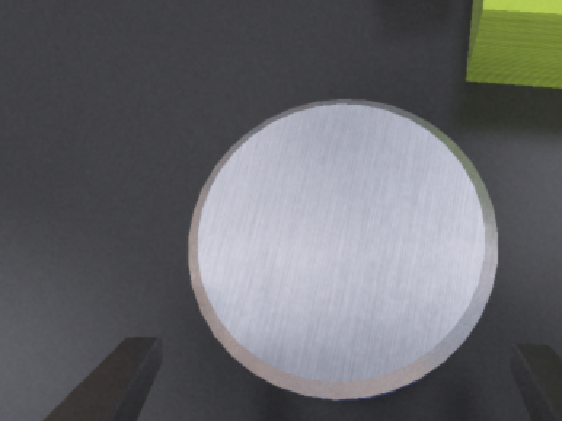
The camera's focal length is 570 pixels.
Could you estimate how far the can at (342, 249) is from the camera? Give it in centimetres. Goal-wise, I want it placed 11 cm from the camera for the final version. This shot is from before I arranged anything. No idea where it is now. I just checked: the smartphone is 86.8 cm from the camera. about 15 cm
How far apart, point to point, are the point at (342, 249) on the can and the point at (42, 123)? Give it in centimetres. about 13.6 cm
